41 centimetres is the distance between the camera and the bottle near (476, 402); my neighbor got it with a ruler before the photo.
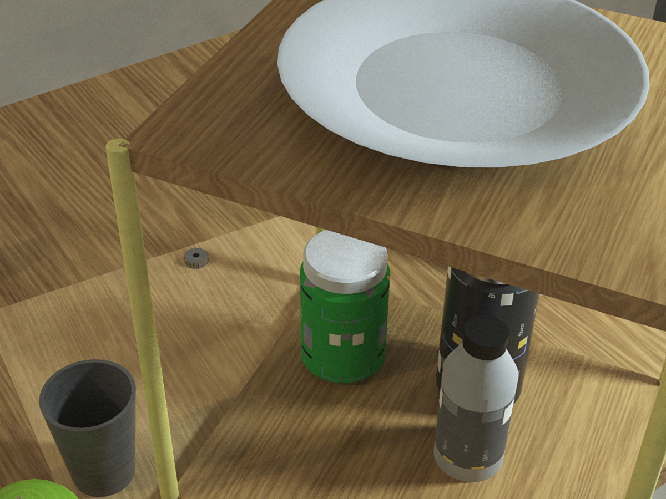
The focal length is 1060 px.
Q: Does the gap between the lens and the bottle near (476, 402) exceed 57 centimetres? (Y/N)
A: N.
